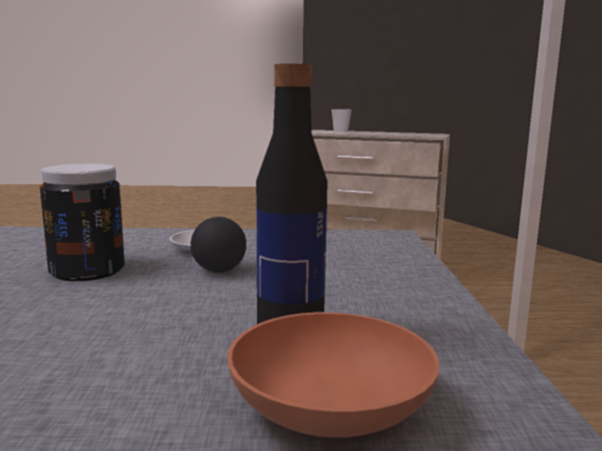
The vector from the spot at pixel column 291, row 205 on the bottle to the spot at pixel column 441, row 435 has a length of 20 centimeters.
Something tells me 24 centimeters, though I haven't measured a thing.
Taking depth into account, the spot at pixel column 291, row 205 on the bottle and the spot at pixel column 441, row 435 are 20 centimeters apart.
